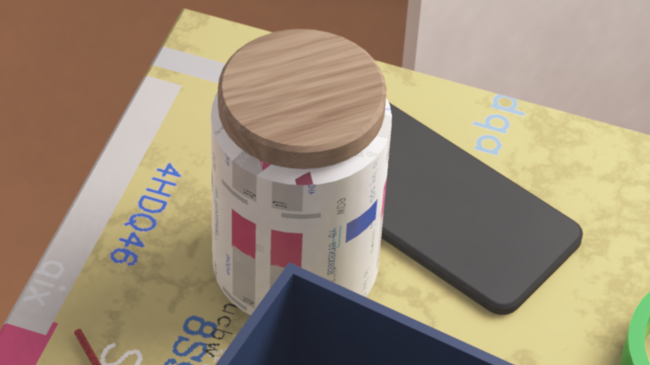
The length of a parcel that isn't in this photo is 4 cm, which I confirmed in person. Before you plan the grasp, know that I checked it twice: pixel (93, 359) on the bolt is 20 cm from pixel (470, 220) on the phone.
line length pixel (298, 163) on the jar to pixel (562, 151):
22 cm.
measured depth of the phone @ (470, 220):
96 cm.
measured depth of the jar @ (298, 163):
83 cm.
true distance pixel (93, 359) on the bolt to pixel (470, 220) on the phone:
20 cm.
